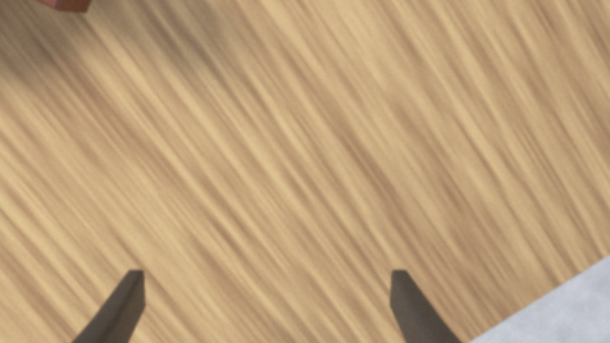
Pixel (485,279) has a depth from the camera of 20.3 centimetres.
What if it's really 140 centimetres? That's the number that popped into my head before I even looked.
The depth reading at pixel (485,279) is 20.3 centimetres.
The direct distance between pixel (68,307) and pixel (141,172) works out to 5.9 centimetres.
